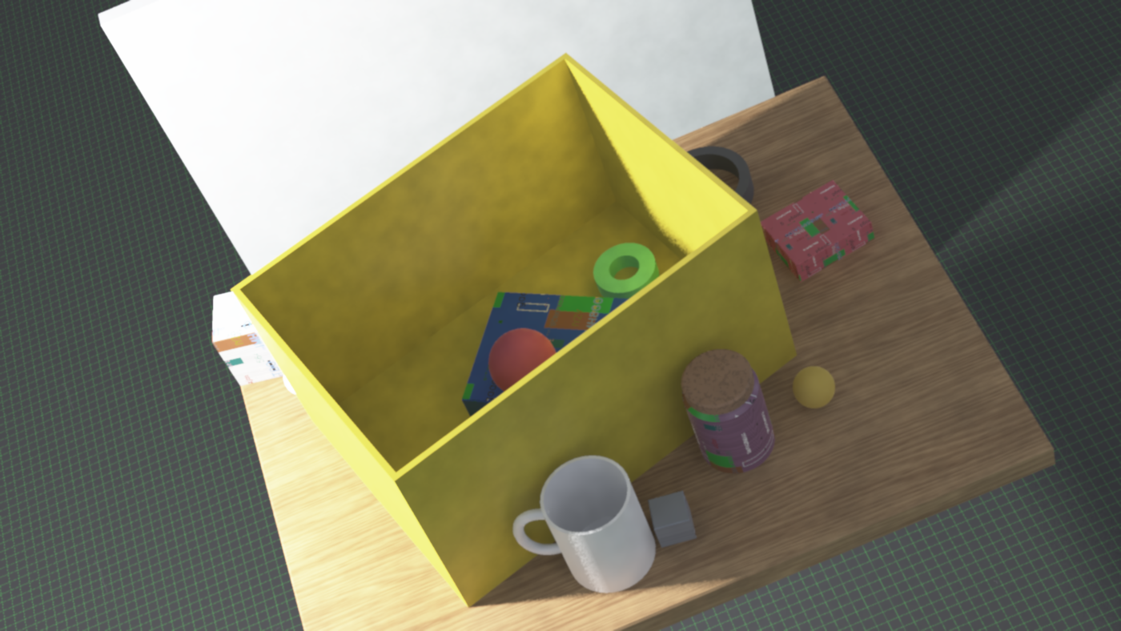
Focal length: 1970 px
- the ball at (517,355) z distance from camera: 1.88 m.
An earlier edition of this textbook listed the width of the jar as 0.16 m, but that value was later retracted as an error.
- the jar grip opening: 0.07 m.
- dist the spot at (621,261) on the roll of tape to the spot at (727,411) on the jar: 0.3 m.
